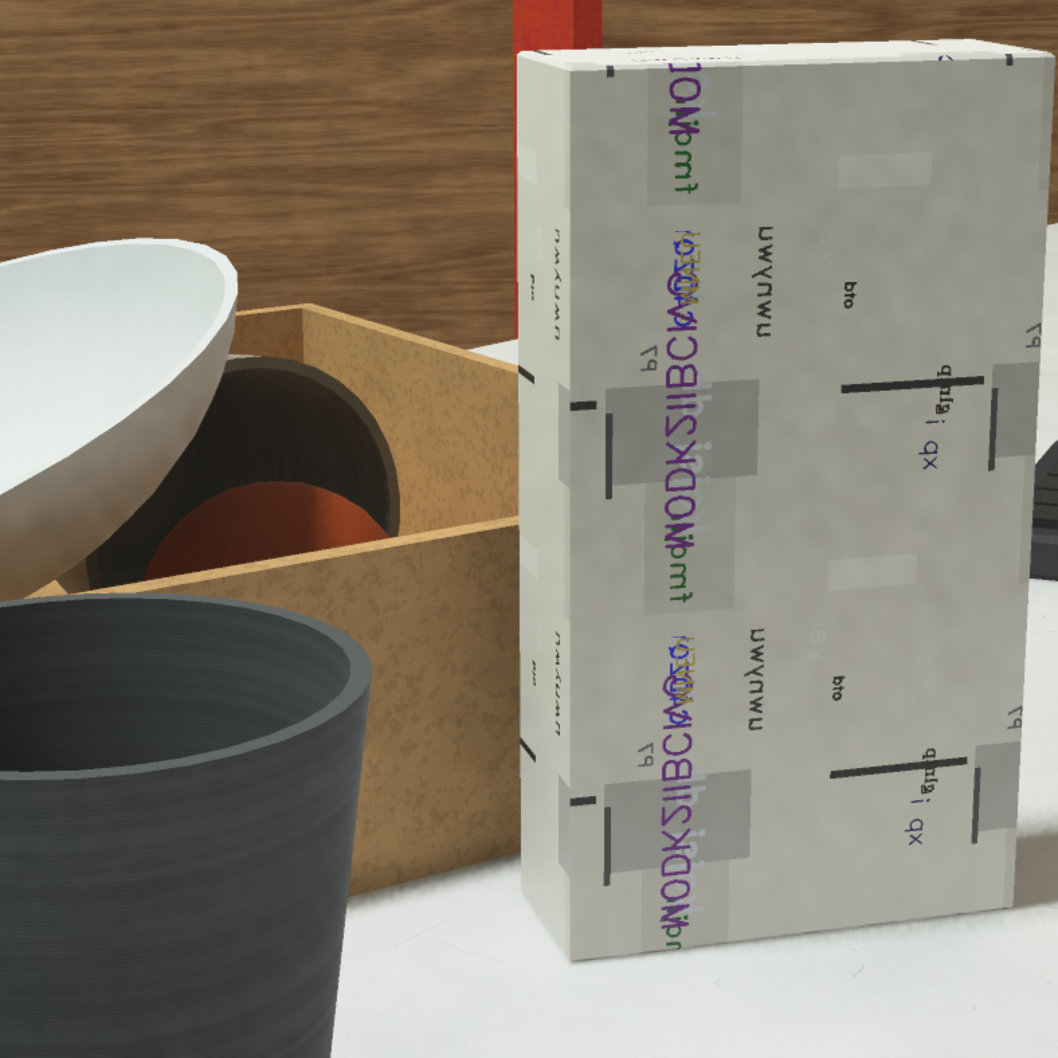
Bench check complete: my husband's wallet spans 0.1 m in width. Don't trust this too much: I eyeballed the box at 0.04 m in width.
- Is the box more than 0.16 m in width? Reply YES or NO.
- NO
